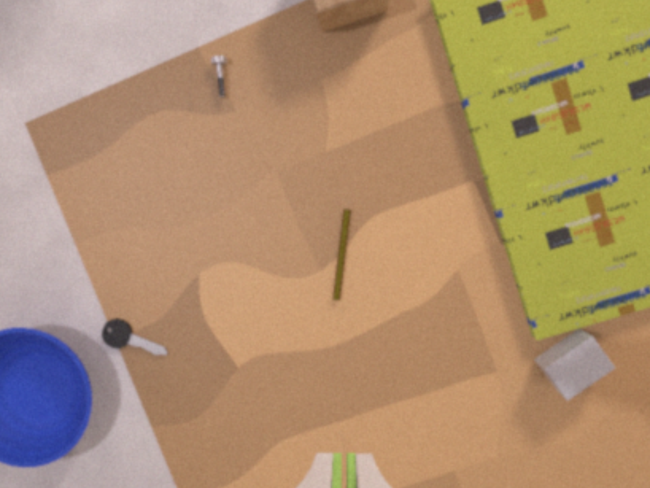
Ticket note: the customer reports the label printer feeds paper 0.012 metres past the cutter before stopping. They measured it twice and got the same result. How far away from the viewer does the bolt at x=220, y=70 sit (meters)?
0.417

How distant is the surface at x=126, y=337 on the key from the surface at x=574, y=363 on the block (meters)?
0.27

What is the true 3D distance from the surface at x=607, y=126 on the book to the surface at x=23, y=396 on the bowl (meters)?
0.394

